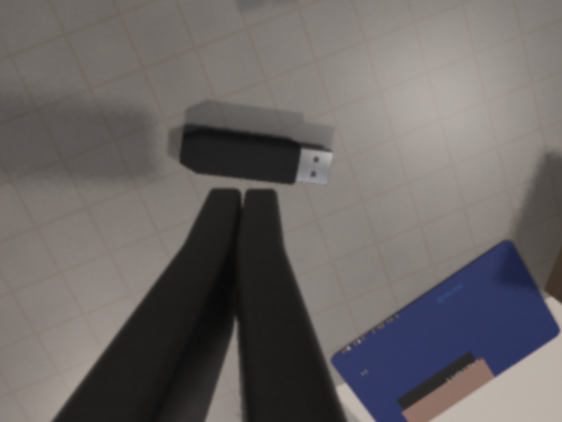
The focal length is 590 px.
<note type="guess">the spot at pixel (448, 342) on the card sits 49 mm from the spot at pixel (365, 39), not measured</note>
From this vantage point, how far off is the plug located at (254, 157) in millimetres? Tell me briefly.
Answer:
Roughly 197 mm.
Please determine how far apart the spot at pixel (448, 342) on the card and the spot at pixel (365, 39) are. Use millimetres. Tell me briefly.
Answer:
Just about 128 mm.
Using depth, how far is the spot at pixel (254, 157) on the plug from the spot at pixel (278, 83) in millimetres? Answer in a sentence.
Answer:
It's about 27 mm.
